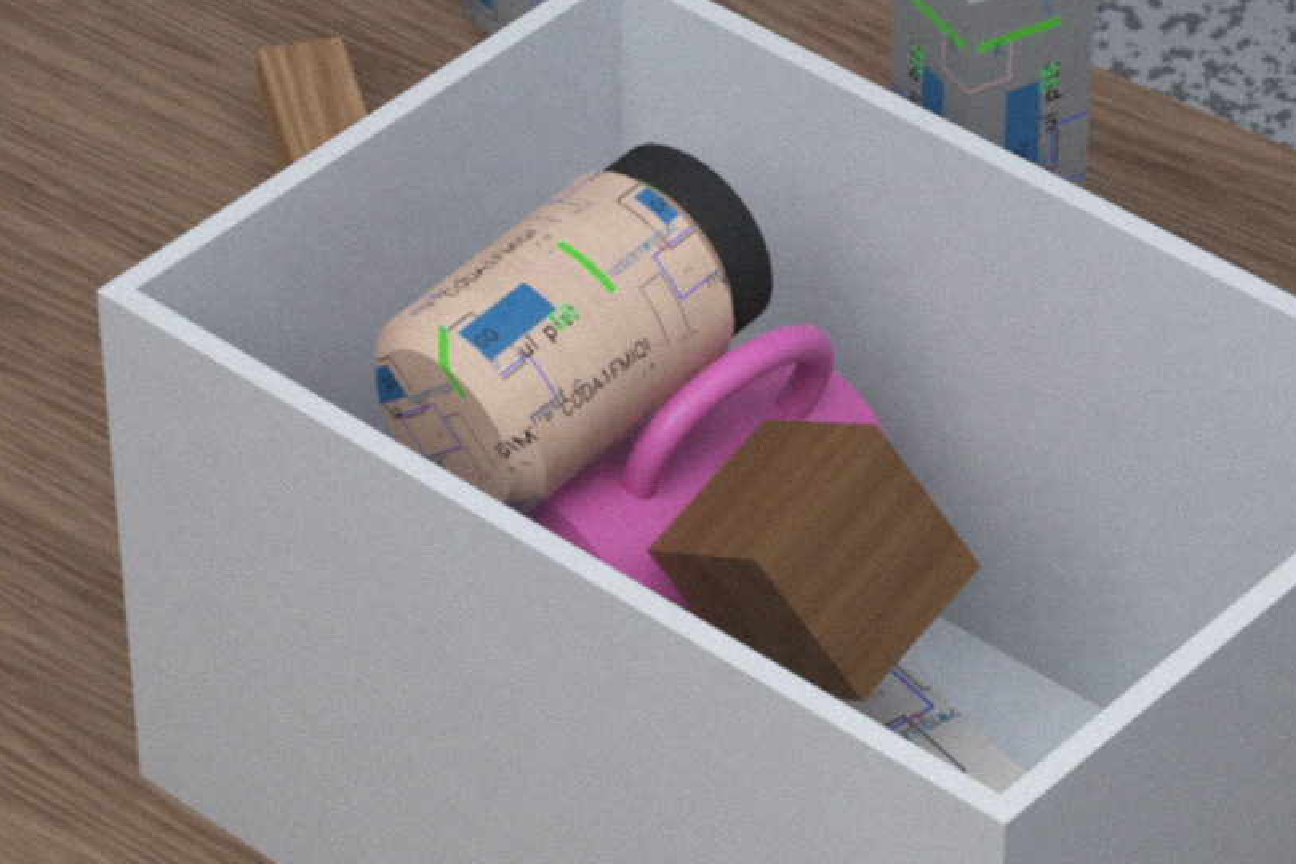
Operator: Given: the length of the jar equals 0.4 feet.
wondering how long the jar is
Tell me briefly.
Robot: It's 0.4 feet.
